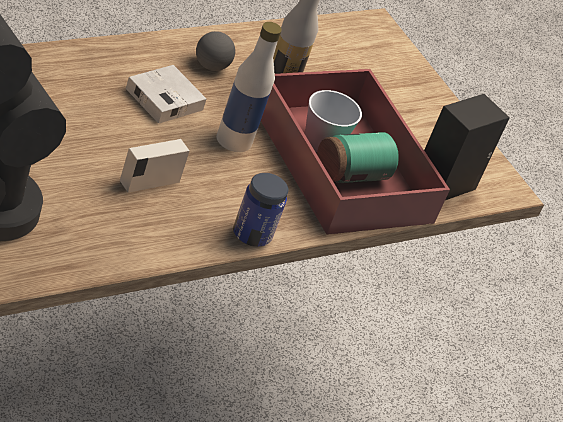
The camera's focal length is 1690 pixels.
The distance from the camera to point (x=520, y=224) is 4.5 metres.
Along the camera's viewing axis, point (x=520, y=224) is 4.5 metres out.
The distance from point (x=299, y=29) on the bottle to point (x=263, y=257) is 0.5 metres.
